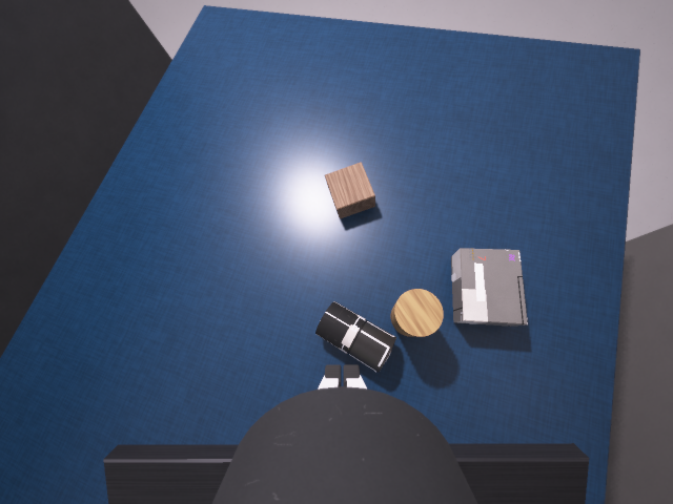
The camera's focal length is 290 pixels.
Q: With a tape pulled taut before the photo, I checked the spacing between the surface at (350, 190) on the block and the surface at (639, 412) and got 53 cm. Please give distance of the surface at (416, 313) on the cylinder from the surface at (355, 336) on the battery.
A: 4.1 cm
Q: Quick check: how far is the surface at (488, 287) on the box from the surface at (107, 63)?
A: 48.9 cm
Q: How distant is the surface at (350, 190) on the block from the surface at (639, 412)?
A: 53 cm
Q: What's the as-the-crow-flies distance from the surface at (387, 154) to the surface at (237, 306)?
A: 17.1 cm
